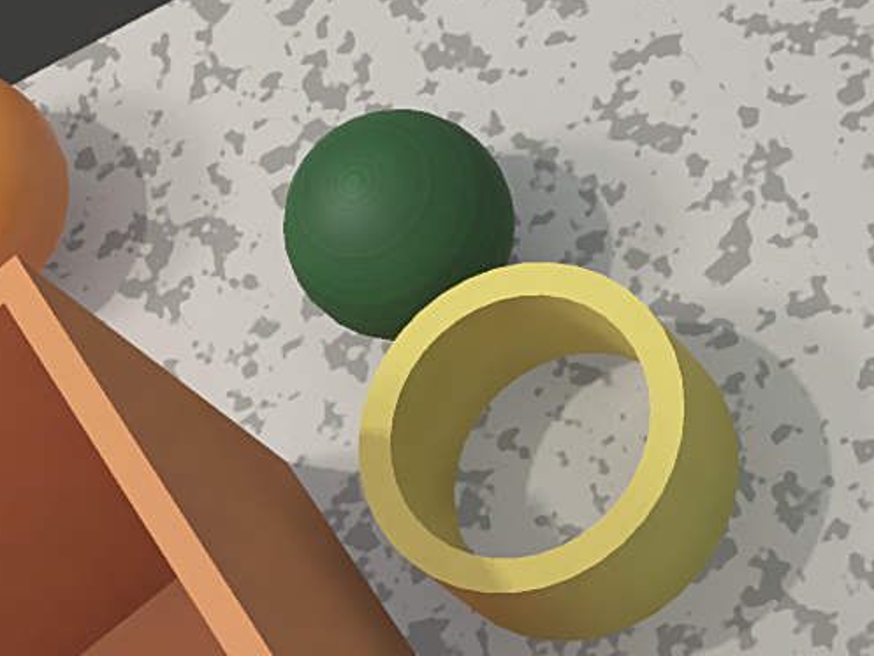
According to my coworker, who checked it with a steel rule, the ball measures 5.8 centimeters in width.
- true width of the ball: 5.8 centimeters
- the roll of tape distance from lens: 95.3 centimeters
